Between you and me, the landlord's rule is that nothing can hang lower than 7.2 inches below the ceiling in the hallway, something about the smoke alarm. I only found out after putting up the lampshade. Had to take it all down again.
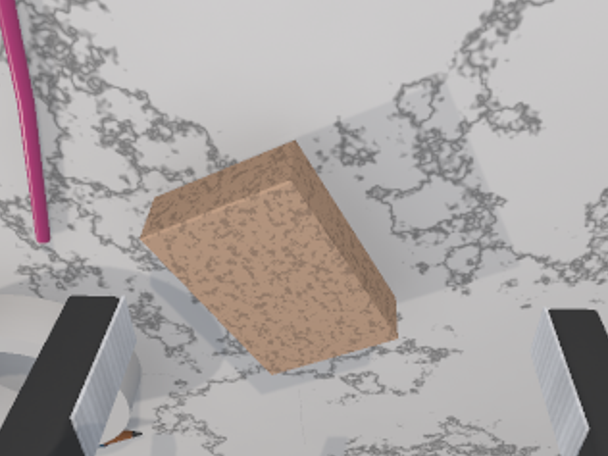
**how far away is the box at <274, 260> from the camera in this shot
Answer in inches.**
9.3 inches

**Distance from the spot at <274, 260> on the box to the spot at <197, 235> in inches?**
1.2 inches

